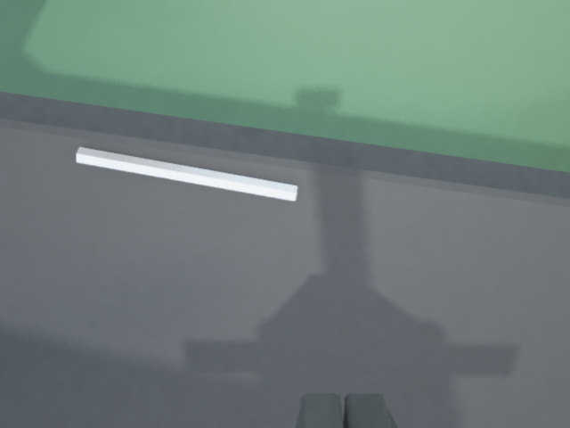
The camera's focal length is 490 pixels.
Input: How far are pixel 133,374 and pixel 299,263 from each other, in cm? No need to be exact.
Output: 9 cm
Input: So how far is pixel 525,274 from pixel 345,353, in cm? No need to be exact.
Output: 7 cm
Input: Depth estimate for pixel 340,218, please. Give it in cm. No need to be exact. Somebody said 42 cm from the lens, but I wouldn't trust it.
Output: 16 cm
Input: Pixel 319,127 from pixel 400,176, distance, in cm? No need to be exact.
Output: 82 cm
